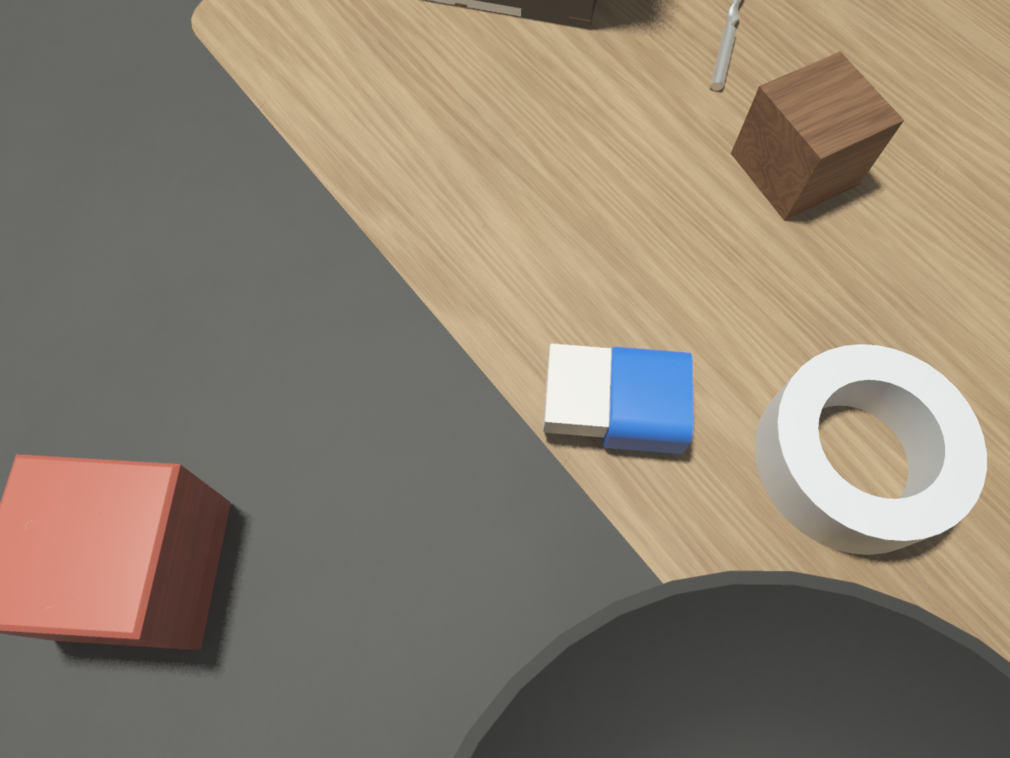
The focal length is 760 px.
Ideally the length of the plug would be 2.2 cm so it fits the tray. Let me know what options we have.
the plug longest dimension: 3.8 cm.
